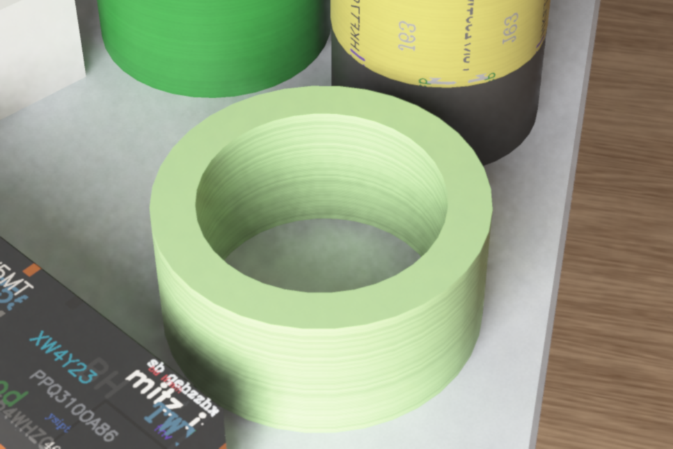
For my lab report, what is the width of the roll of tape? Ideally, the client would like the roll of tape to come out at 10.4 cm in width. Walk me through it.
Depth ~ 46.8 cm
Opposite edges: (158, 277), (489, 240)
Apparent span = sqrt((489 - 158)**2 + (277 - 240)**2) = 333 px
Focal length ~ 1590 px
True span = depth * apparent span / focal length = 46.8 * 333 / 1590 = 9.8 cm
